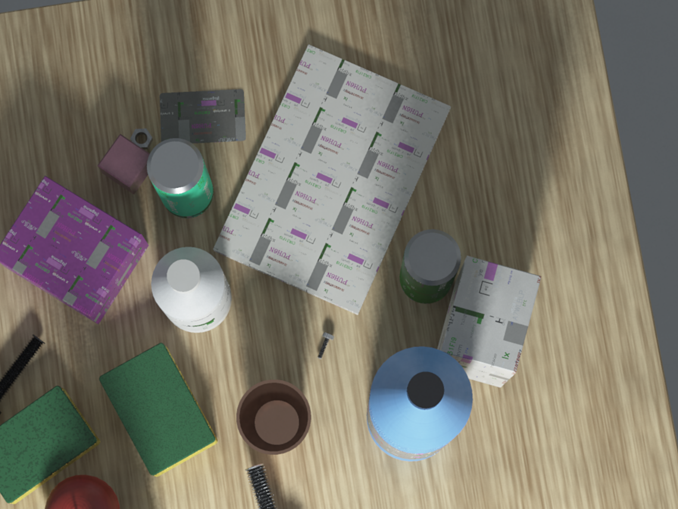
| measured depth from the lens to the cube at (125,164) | 5.6 feet |
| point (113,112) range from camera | 5.7 feet |
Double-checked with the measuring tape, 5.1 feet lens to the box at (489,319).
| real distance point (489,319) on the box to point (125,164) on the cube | 1.3 feet |
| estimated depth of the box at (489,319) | 5.1 feet |
